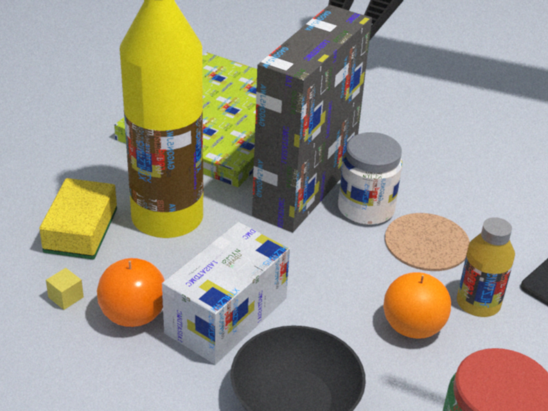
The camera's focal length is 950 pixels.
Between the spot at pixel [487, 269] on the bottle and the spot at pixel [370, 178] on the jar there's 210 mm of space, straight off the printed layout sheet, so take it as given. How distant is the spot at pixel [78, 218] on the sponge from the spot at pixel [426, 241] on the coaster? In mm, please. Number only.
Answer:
469
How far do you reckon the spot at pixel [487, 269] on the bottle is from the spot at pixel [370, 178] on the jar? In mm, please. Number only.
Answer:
210
